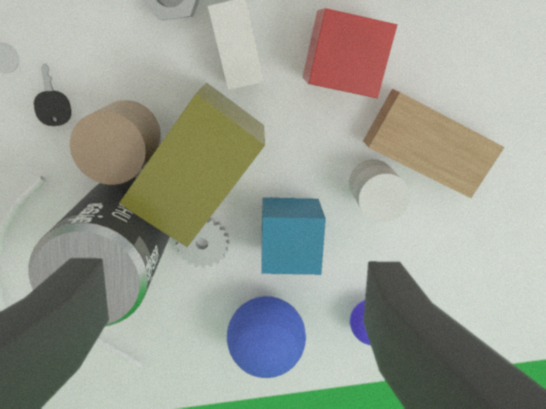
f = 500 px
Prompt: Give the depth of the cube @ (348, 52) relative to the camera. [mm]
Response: 326 millimetres

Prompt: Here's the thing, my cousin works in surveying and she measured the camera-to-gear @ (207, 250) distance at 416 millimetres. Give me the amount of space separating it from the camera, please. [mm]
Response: 416 millimetres

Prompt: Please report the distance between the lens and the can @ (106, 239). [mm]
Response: 300 millimetres

